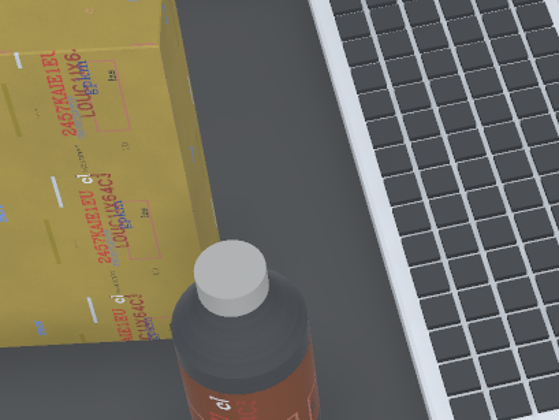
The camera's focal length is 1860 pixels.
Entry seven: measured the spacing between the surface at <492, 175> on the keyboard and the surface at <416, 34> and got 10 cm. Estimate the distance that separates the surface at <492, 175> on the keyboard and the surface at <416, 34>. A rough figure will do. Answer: 10 cm
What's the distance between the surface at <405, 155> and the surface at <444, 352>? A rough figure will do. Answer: 12 cm
